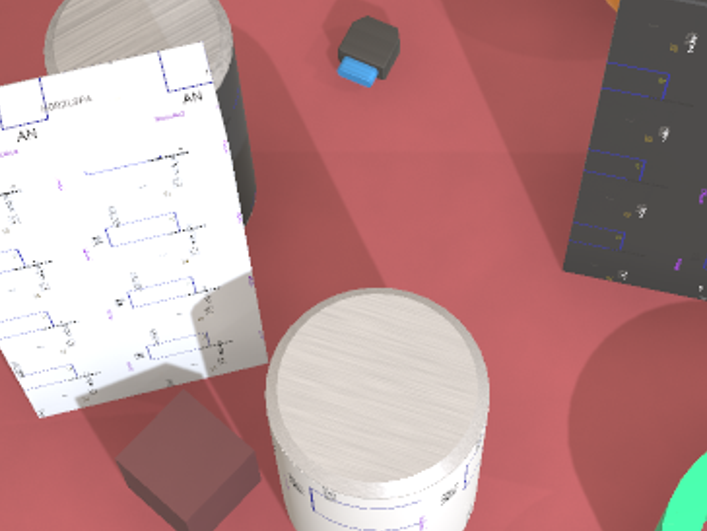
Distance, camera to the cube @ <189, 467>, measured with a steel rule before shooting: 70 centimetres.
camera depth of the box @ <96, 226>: 61 centimetres
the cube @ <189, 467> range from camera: 70 centimetres
